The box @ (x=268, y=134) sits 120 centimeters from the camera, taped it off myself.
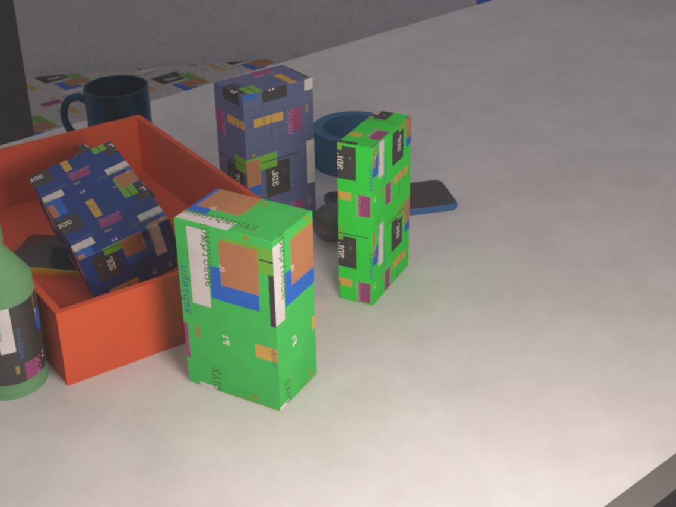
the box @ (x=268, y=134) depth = 120 centimeters
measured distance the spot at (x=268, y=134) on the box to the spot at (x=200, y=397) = 35 centimeters
